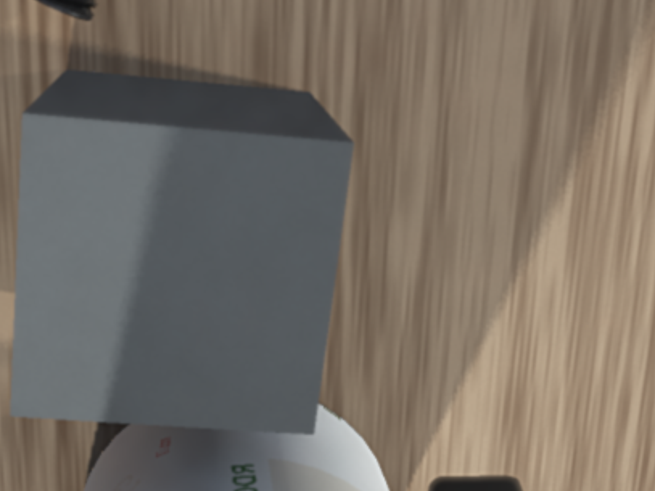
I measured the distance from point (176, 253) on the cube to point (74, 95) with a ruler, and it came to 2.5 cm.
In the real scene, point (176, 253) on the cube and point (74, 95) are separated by 2.5 cm, point to point.
